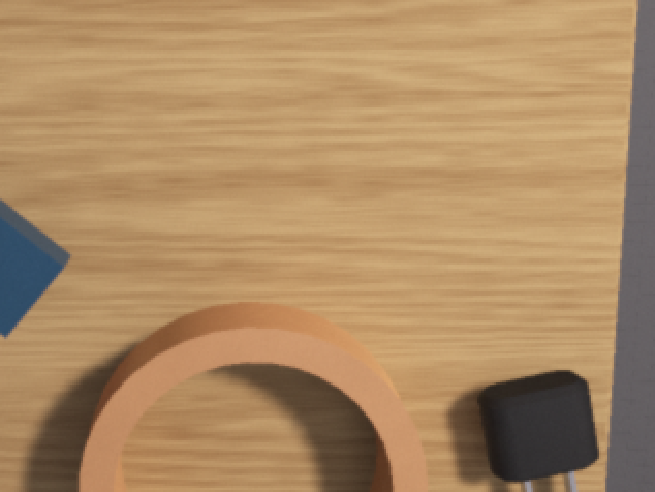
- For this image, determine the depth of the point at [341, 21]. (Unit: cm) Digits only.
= 25.7
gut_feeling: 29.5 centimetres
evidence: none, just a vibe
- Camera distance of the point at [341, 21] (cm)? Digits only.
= 25.7
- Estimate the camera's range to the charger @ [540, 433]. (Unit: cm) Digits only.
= 27.5
